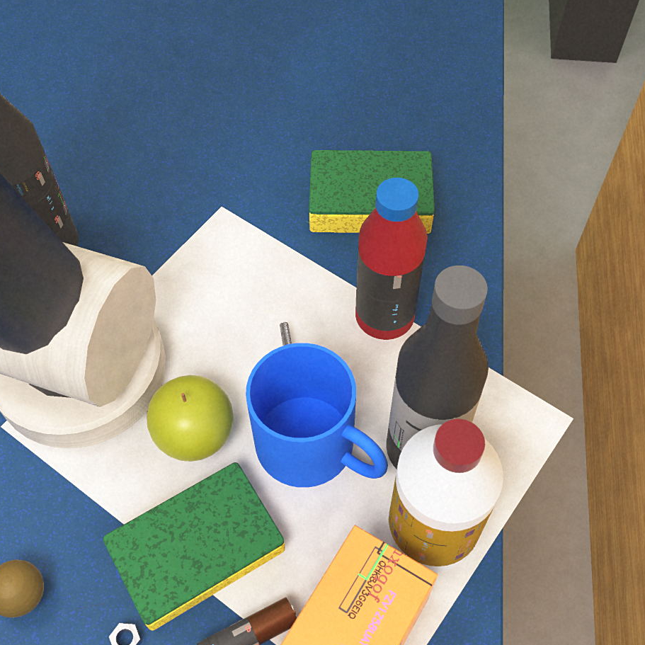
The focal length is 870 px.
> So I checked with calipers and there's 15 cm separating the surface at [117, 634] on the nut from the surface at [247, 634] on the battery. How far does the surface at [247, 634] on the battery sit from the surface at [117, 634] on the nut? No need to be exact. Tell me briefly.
15 cm
